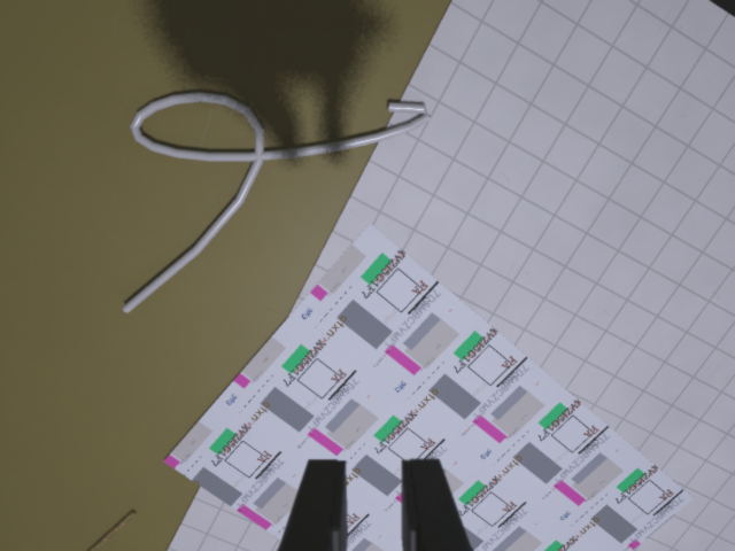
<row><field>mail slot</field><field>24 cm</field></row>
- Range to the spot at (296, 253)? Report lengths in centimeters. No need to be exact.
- 31 cm
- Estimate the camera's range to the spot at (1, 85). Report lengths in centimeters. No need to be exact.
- 28 cm
